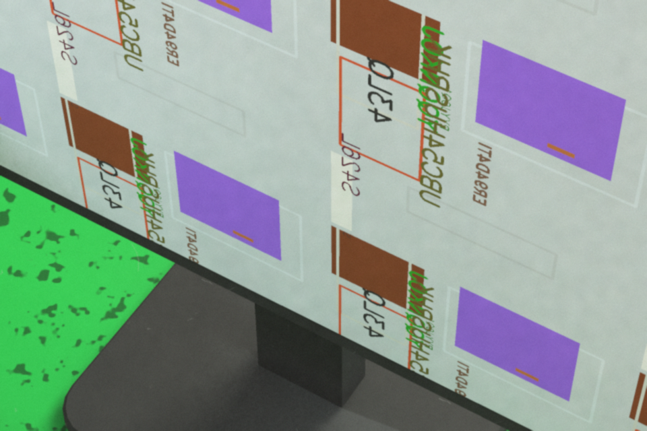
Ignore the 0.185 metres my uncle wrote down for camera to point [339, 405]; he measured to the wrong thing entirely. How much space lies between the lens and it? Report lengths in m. 0.962 metres
